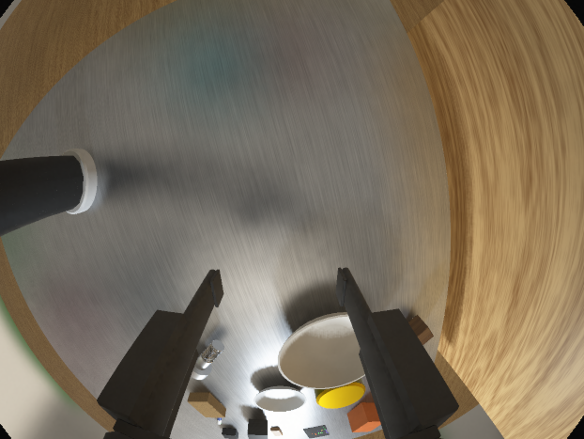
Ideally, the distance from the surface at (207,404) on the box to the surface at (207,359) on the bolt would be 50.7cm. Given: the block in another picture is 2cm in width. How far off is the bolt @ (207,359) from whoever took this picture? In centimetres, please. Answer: 24.1cm.
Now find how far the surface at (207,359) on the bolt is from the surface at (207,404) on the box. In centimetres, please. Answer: About 15.3cm, straight-line.
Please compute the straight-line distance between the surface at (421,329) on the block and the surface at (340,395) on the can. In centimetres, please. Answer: About 16.5cm apart.
